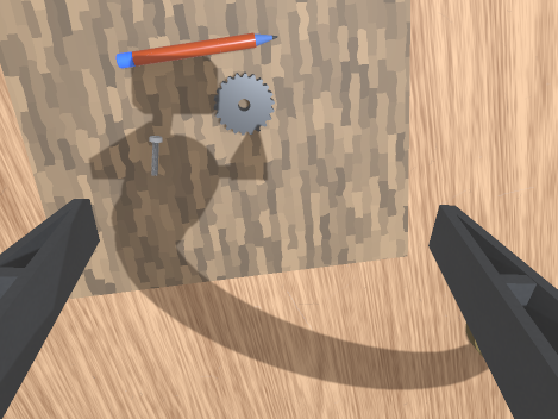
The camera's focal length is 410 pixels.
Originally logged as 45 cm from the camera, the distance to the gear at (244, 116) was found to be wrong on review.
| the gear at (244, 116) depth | 34 cm |
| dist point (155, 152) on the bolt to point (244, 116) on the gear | 9 cm |
